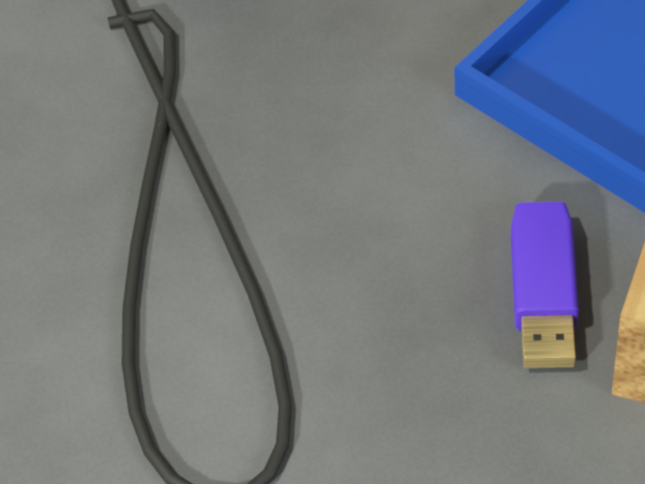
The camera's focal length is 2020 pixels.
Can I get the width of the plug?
1.5 centimetres
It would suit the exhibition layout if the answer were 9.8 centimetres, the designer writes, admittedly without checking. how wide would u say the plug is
1.5 centimetres
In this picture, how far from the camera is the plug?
47.8 centimetres
